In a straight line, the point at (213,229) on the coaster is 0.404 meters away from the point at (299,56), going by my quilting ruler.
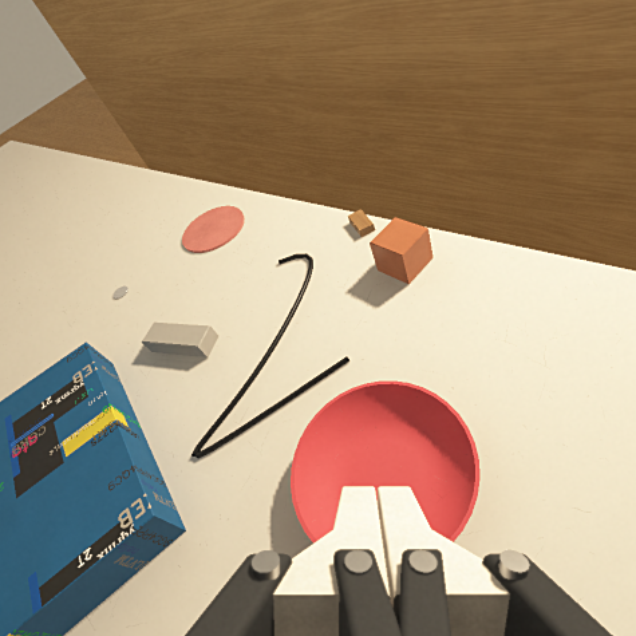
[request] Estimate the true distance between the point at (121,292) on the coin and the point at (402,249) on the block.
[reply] 0.401 meters
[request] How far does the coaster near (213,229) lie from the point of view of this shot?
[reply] 0.643 meters
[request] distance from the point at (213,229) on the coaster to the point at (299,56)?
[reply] 0.404 meters
